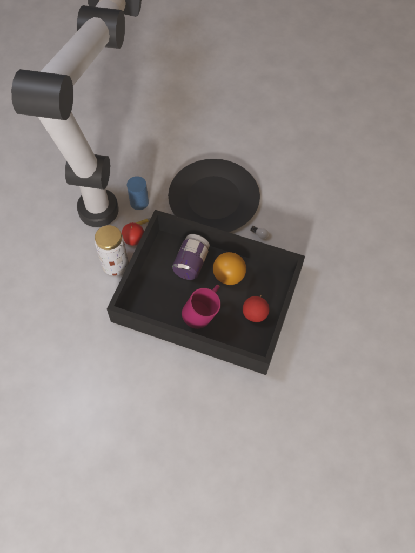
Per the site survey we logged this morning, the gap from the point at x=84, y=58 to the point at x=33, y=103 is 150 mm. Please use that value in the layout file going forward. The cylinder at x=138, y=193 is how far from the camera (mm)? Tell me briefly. 1264 millimeters.
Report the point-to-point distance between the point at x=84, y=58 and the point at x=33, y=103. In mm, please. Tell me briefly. Straight line: 150 millimeters.
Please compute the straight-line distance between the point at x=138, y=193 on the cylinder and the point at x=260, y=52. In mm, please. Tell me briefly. 554 millimeters
